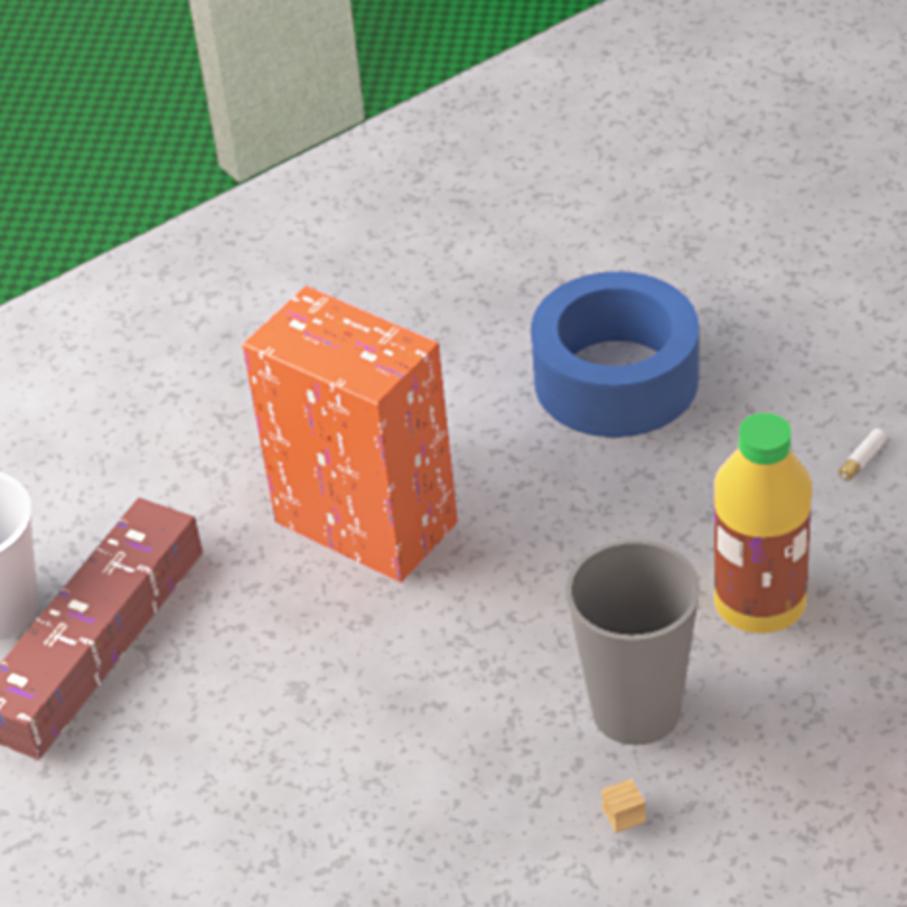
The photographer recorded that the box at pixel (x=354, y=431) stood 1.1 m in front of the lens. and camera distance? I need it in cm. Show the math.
Distance ≈ 110.0 cm (your figure)
No estimate is needed, so the answer is 110.0 cm.
